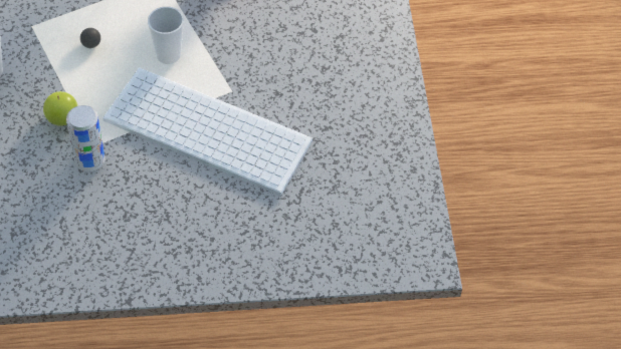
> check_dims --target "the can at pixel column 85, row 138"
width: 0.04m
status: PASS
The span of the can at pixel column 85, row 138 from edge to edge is 0.04m.
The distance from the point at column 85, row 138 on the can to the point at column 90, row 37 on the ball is 0.22m.
